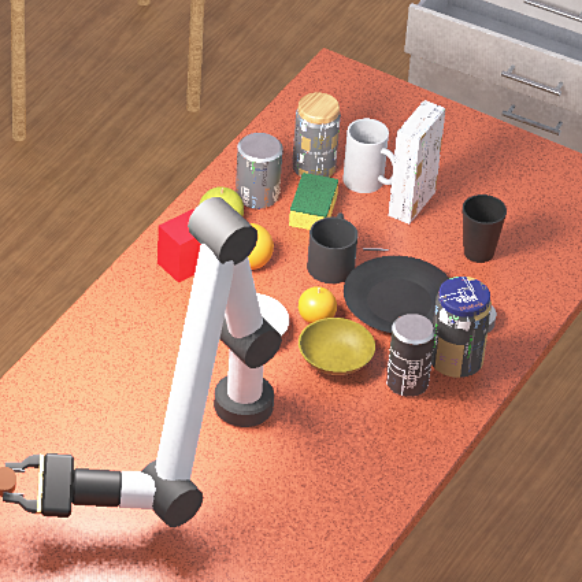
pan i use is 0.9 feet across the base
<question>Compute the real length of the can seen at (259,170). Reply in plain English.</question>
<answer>Looks like 0.4 feet.</answer>
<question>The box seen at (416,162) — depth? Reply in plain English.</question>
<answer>Somewhere near 14.8 feet.</answer>
